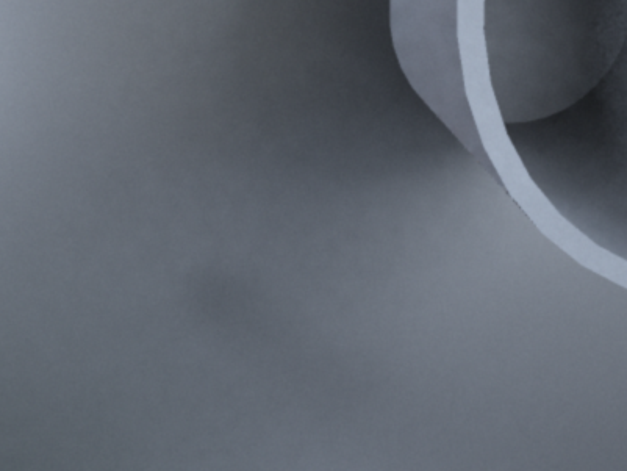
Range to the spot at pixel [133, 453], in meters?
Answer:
0.193 m
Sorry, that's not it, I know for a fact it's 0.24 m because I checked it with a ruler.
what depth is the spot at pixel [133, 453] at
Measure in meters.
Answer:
0.24 m
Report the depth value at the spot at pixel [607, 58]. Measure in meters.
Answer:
0.226 m
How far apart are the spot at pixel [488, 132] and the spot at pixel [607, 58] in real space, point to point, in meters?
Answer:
0.12 m
